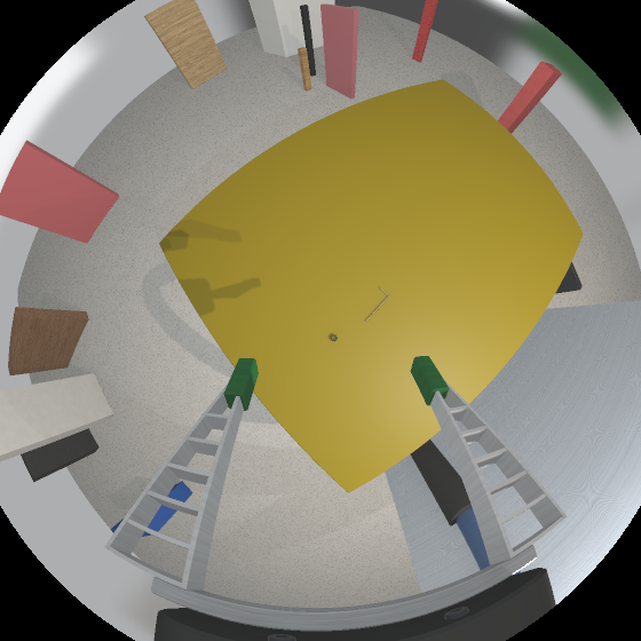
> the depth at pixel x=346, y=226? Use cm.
35.4
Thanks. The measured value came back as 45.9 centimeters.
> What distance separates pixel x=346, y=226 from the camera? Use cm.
45.9
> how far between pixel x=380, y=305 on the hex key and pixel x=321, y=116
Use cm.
219.9
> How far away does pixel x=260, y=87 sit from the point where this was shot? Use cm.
162.5
